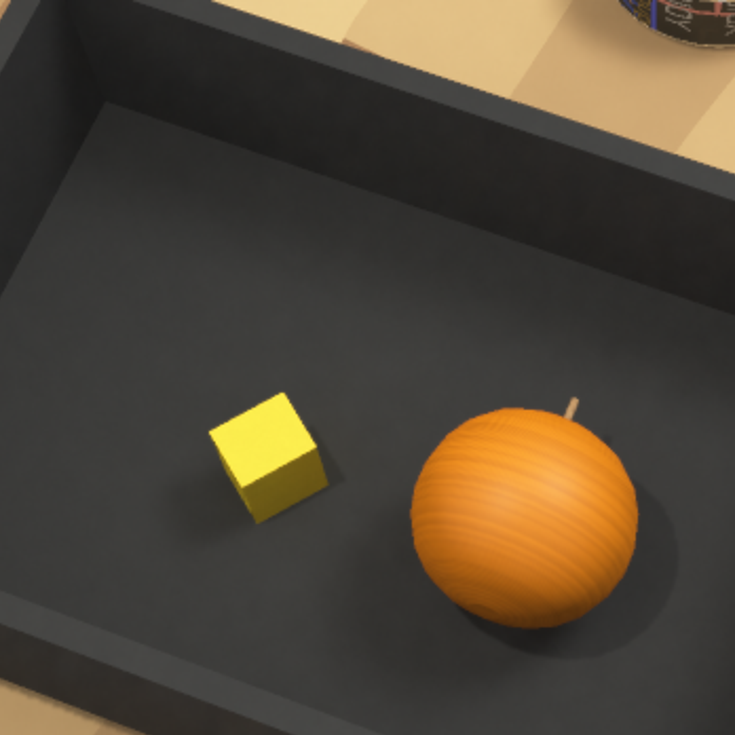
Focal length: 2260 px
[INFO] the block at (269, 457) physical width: 3 cm
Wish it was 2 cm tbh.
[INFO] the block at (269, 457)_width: 3 cm
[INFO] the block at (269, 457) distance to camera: 67 cm
